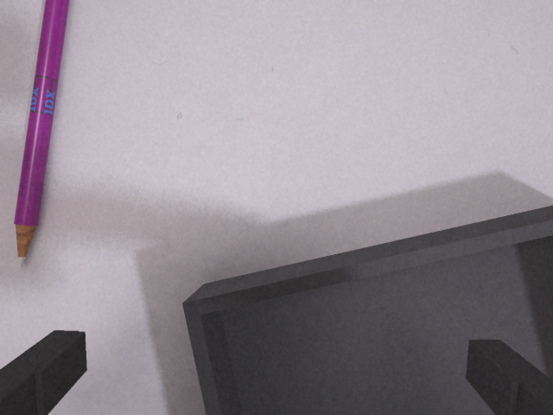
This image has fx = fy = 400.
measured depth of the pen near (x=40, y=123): 0.15 m.
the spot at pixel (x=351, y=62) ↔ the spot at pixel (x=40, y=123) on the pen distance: 0.12 m.
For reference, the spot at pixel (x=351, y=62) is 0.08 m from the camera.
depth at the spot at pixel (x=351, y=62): 0.08 m.
